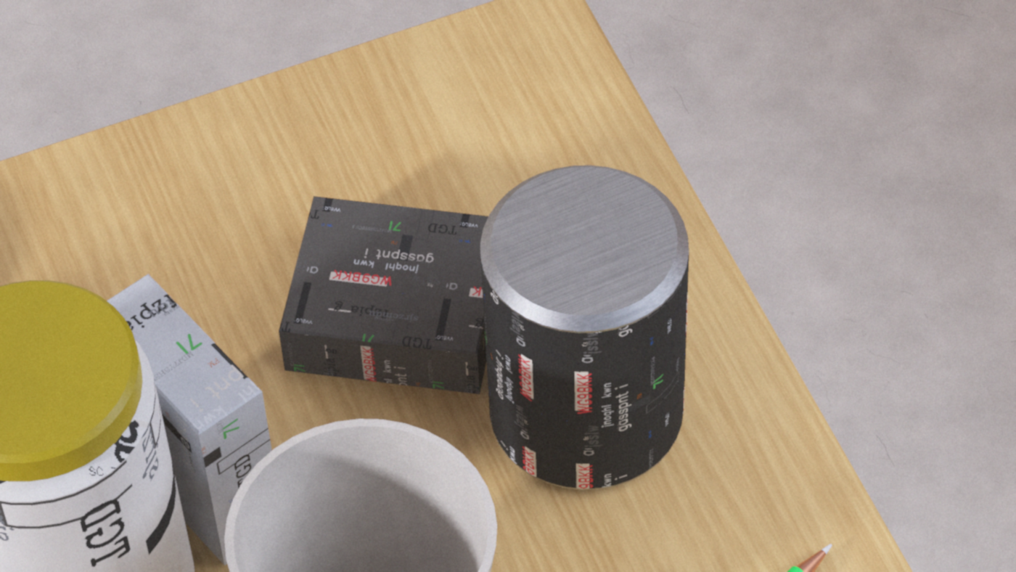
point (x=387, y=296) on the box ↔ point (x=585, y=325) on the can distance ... 0.13m
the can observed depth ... 1.05m
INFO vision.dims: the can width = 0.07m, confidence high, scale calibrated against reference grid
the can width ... 0.07m
